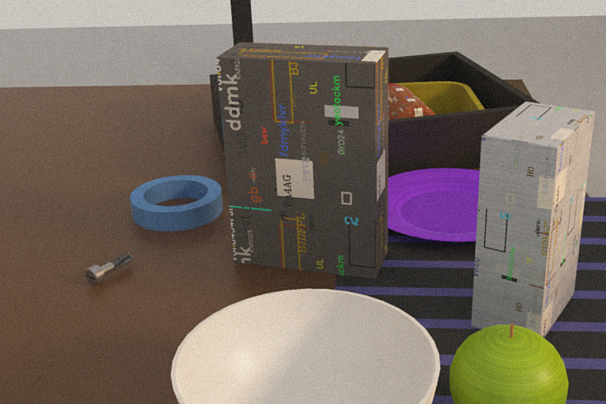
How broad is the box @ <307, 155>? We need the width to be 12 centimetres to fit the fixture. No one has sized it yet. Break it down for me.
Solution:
Distance ≈ 78.6 cm
Endpoints: (225, 160), (388, 160)
Apparent size = 388 − 225 = 163 px
Focal length ≈ 800 px
Real size = distance × apparent size / focal length = 78.6 × 163 / 800 = 16.0 cm
